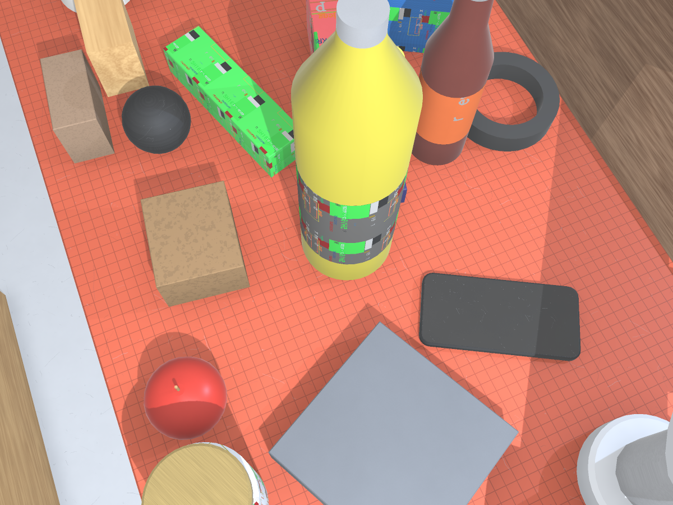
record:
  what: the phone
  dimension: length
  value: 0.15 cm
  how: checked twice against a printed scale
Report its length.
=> I think there's been a mix-up: it looks like 0.146 meters, not 0.15 cm.
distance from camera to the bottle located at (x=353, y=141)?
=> about 0.431 meters
